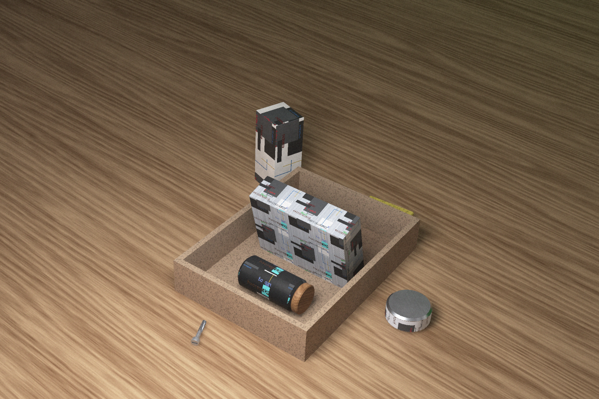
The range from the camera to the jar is 5 feet.
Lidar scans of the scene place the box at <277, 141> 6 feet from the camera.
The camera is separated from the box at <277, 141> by 6 feet.
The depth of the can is 5 feet.
